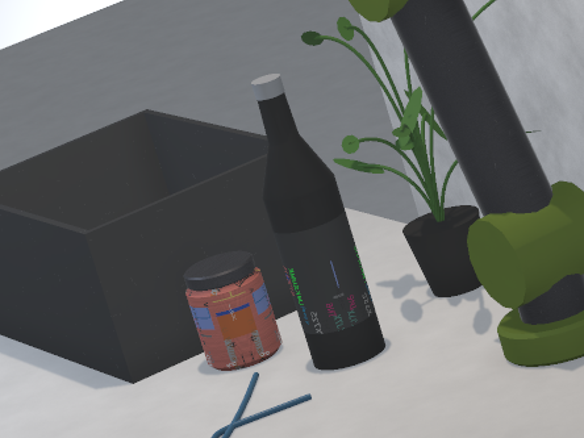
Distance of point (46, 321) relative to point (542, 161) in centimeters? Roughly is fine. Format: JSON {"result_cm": 58}
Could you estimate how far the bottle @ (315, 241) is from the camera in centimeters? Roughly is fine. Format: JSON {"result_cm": 396}
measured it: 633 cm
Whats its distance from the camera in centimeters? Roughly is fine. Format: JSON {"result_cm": 633}
